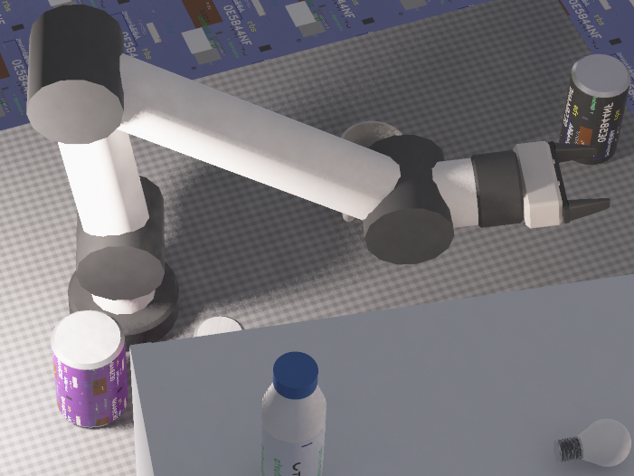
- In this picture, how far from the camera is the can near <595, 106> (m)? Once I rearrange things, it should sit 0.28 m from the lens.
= 2.42
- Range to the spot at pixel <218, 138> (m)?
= 2.1
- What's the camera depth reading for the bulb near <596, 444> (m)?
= 1.55
